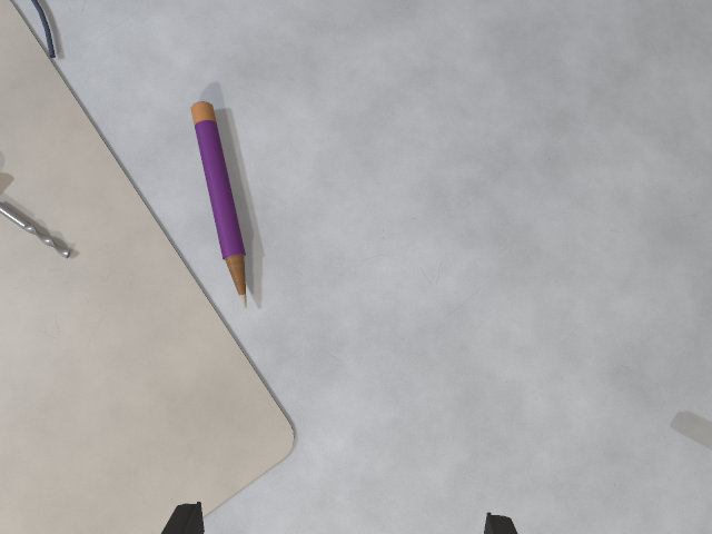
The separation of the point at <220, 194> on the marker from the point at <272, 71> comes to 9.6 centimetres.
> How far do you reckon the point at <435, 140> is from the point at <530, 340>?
14.6 centimetres
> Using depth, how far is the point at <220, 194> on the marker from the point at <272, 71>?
9.6 centimetres
